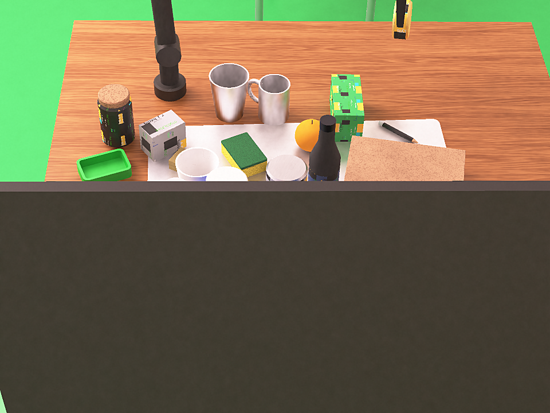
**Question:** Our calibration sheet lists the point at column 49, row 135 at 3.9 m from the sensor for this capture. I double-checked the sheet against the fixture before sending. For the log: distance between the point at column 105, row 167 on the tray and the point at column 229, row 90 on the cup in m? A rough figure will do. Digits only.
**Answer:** 0.4

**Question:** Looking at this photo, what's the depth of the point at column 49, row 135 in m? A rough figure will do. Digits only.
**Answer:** 3.9

